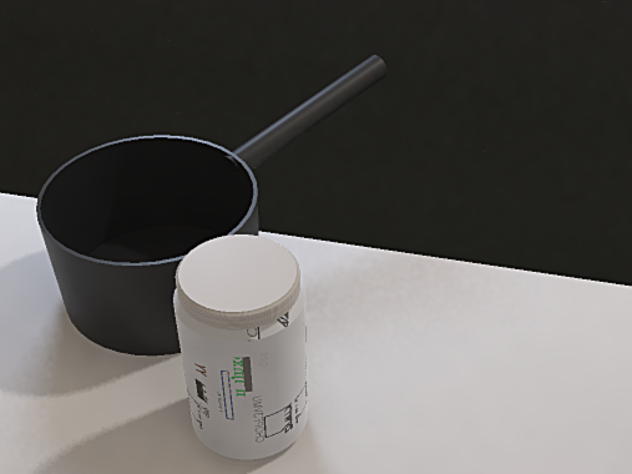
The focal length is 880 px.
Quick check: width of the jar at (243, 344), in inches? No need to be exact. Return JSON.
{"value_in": 3}
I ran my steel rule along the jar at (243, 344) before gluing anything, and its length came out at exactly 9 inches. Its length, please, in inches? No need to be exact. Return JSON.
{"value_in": 9}
